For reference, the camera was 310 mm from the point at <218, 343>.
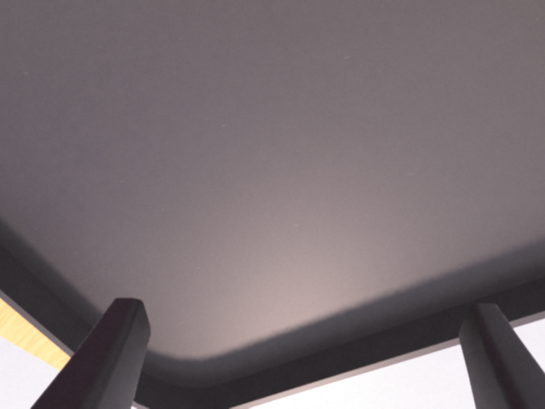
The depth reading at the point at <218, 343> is 310 mm.
